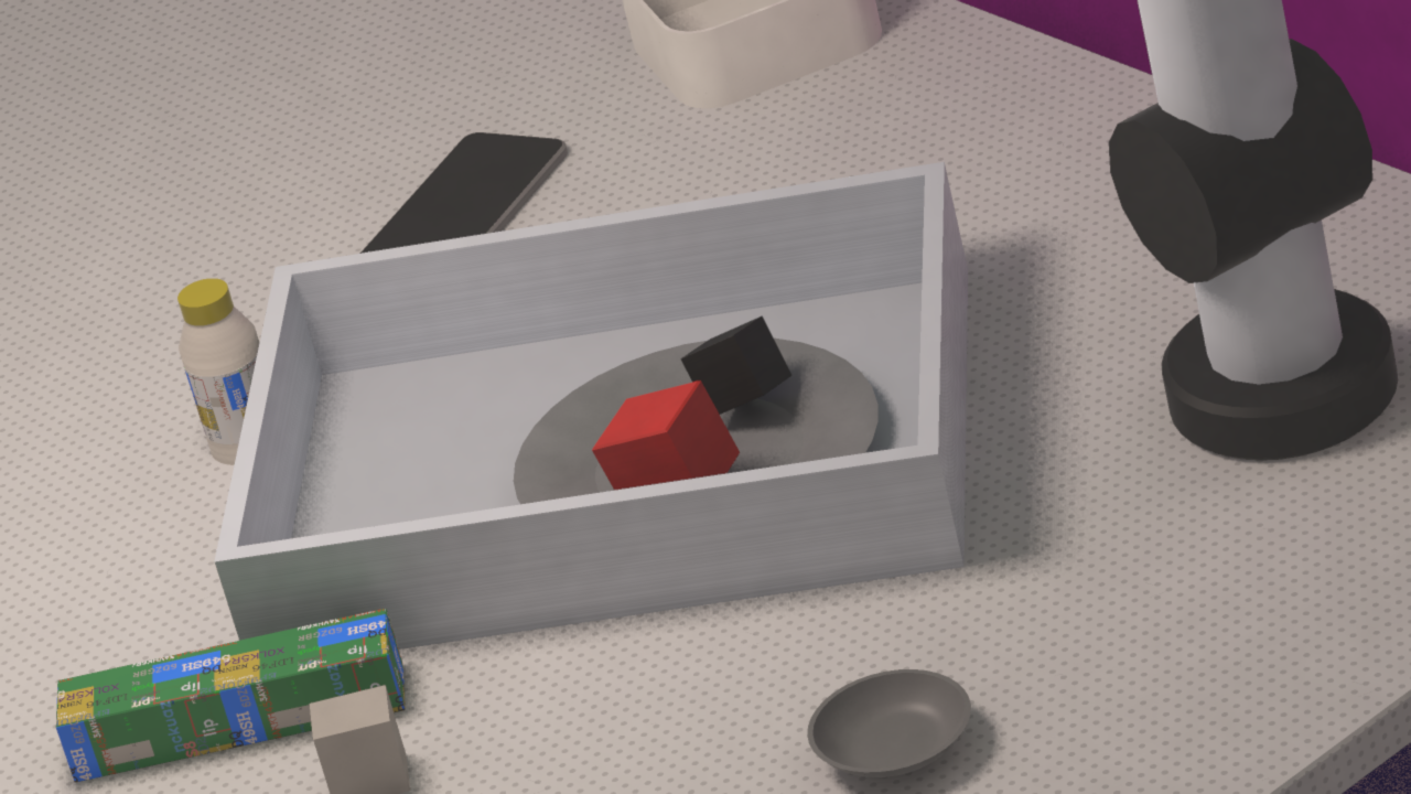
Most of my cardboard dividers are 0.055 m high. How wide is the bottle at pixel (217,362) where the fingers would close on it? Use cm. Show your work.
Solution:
Distance ~ 321.3 cm
Endpoints: (189, 380), (255, 360)
Span in the image = sqrt((255 - 189)**2 + (380 - 360)**2) = 69 px
Focal length ~ 5560 px
Physical span = distance * span in the image / focal length = 321.3 * 69 / 5560 = 4.0 cm
